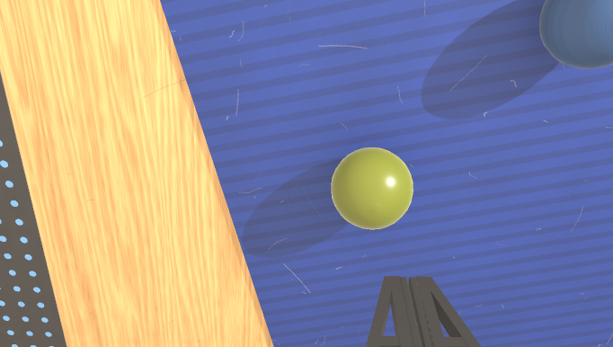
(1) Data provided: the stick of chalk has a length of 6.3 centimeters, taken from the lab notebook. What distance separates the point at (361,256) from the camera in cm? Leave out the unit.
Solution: 26
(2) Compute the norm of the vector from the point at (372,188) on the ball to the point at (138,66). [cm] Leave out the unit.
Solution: 13.2
